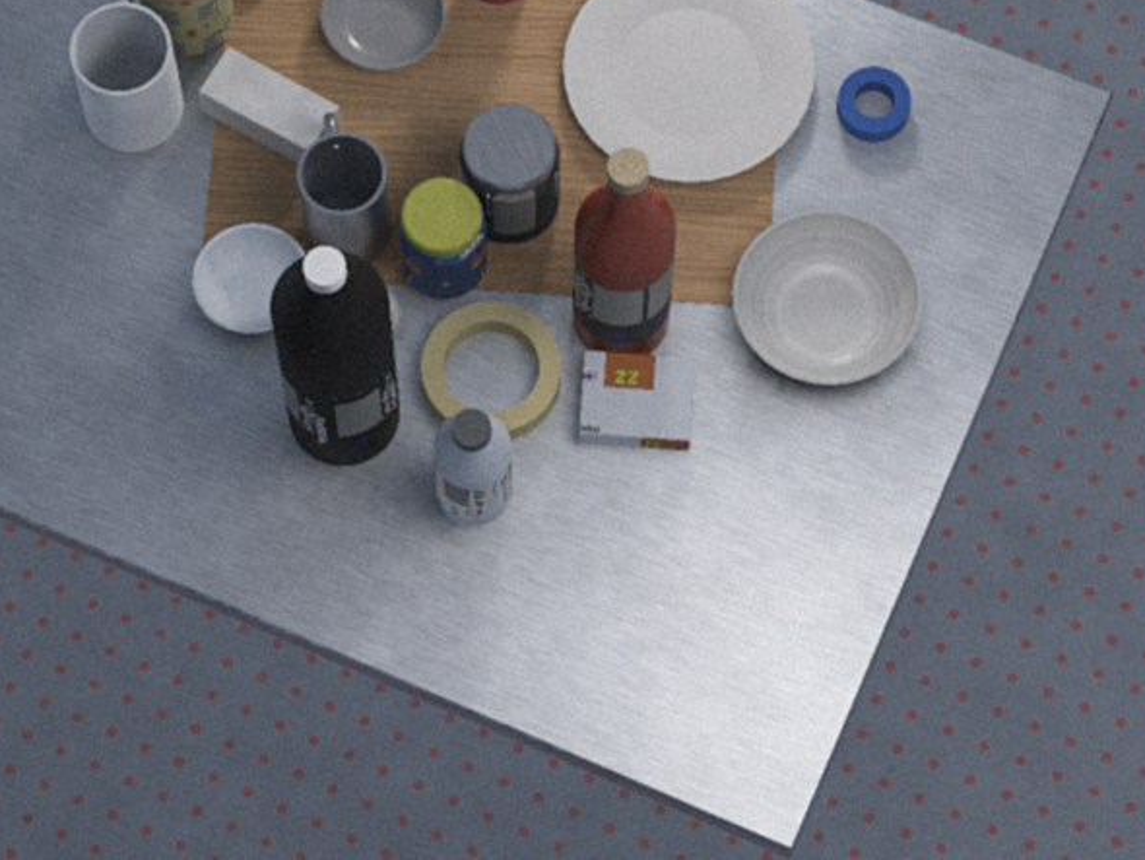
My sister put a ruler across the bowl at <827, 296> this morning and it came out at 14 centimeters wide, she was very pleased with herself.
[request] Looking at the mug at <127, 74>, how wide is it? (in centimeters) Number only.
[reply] 8
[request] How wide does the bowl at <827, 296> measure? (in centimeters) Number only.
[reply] 14
